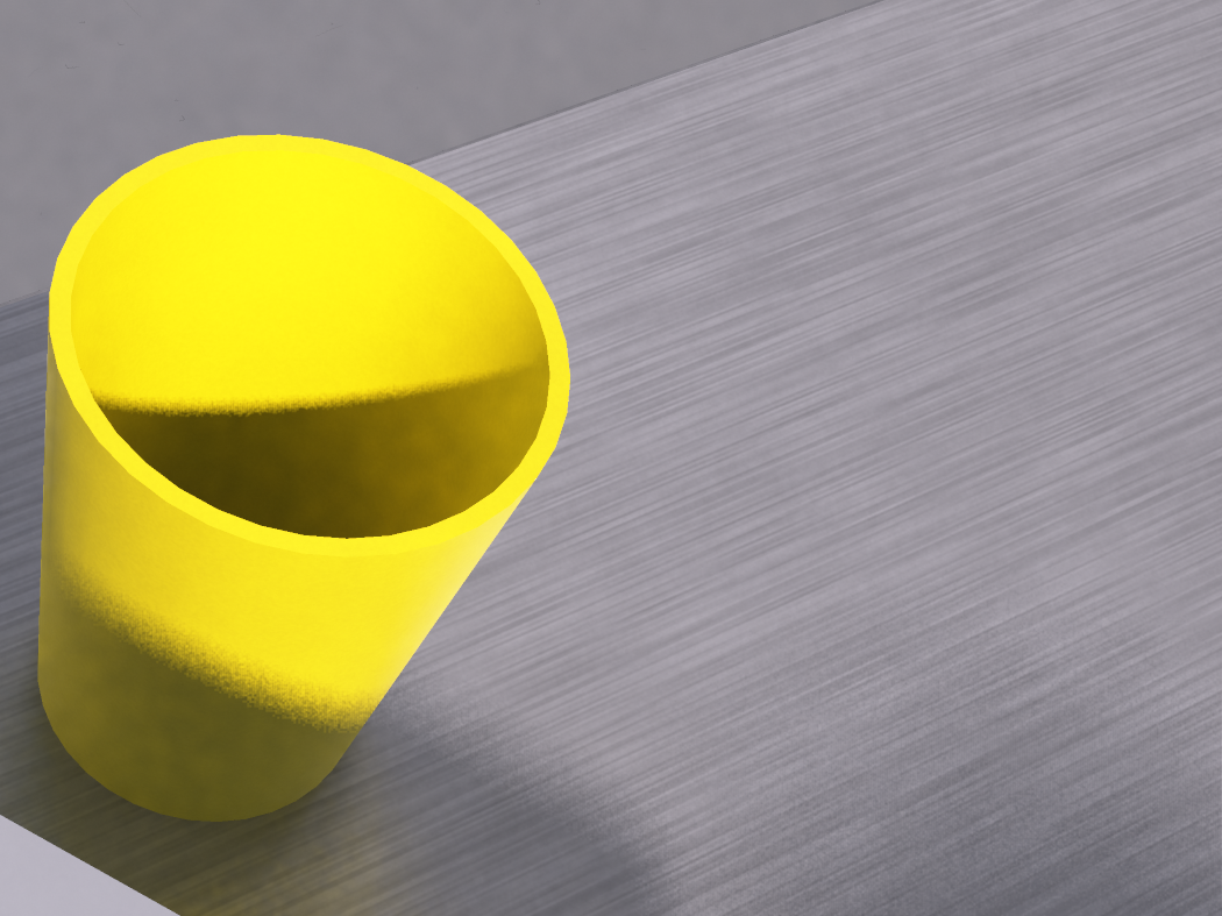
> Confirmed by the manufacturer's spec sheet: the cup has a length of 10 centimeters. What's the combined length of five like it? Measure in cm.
50 centimeters
